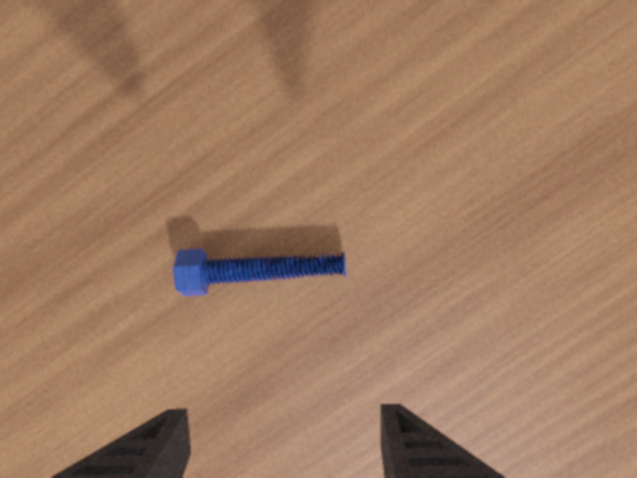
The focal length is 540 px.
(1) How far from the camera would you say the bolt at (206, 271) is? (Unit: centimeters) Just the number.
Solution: 16.1
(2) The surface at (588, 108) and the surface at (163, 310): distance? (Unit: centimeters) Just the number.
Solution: 14.4
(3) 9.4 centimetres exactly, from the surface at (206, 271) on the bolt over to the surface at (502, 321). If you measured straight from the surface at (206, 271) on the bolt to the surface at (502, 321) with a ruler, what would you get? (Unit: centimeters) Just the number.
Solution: 9.4
